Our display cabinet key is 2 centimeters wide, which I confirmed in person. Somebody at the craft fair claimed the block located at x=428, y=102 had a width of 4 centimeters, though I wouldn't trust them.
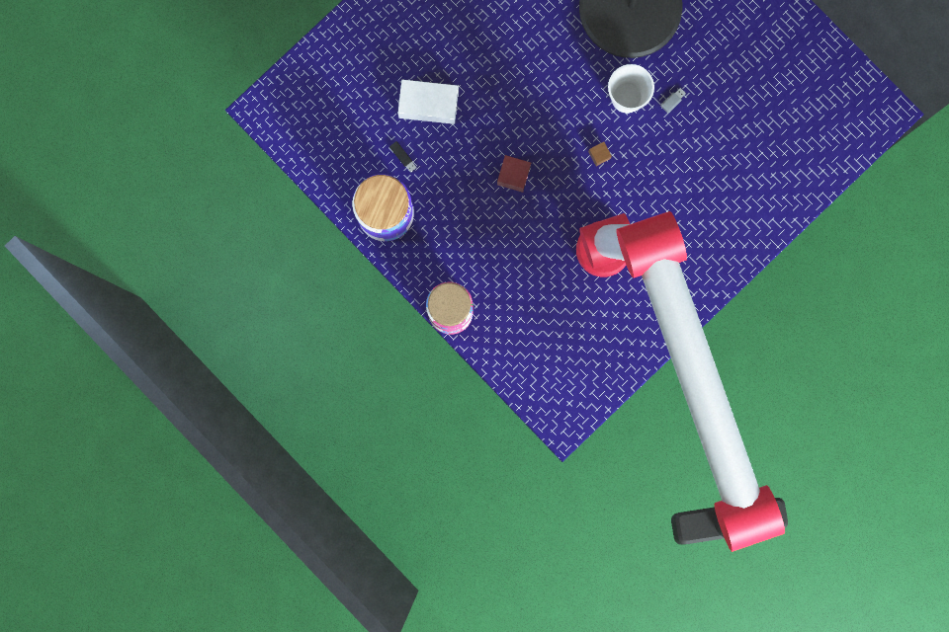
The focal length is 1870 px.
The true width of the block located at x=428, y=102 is 6 centimeters.
